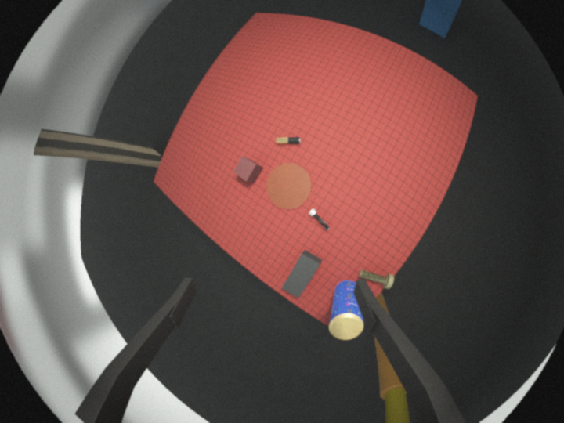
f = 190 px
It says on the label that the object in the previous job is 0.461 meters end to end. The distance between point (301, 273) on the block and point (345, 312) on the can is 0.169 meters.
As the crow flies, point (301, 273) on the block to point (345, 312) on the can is 0.169 meters.
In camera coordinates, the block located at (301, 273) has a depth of 0.459 meters.
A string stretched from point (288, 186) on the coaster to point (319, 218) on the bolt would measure 0.118 meters.
